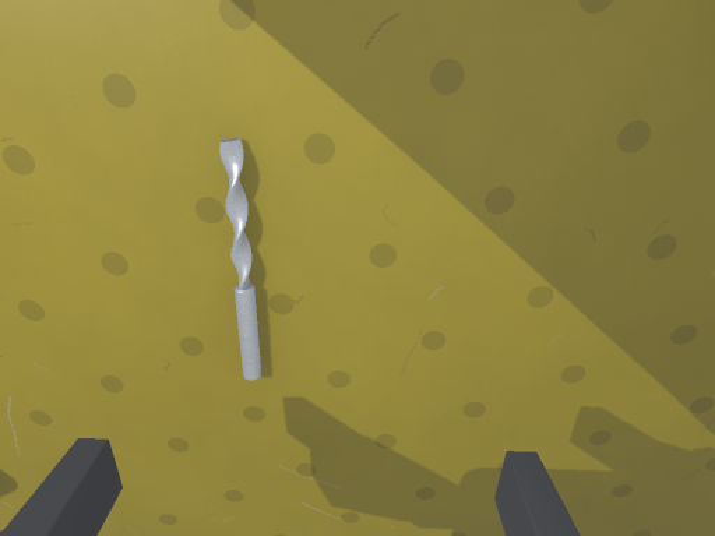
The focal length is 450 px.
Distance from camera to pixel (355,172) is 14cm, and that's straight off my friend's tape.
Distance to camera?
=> Depth: 14cm.
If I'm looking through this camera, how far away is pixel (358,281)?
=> 15.9cm.
